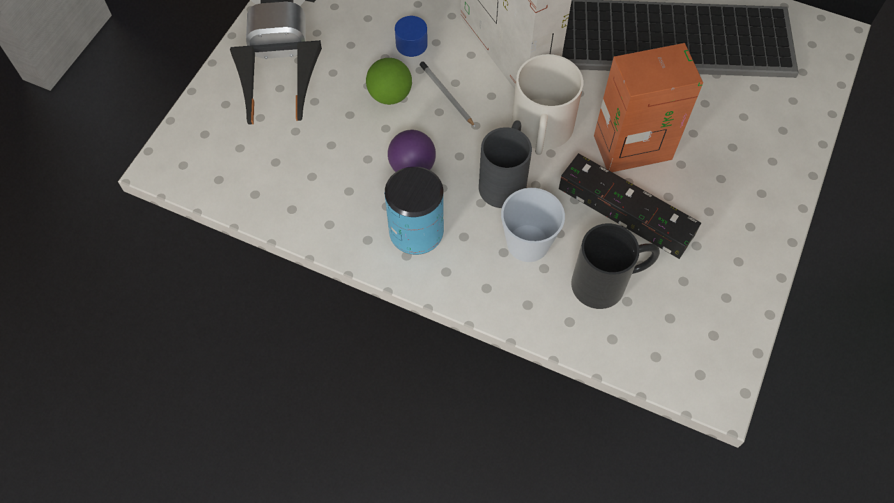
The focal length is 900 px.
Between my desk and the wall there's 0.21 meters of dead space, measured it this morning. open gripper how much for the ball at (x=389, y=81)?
The ball at (x=389, y=81) measures 0.06 meters across.
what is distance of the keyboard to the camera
Measured from the camera, the keyboard is 1.38 meters away.
